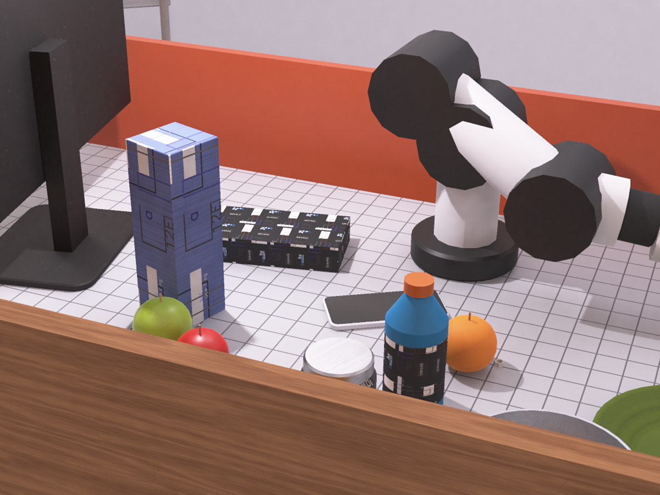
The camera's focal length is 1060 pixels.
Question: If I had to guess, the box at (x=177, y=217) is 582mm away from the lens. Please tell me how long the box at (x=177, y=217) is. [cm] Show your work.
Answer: Distance from the camera ≈ 120.5 cm
Opposite edges: (171, 123), (179, 301)
Size in pixels = √((179 − 171)² + (301 − 123)²) = 178 px
Physical size = distance from the camera × size in pixels / focal length = 120.5 × 178 / 1060 = 20.2 cm
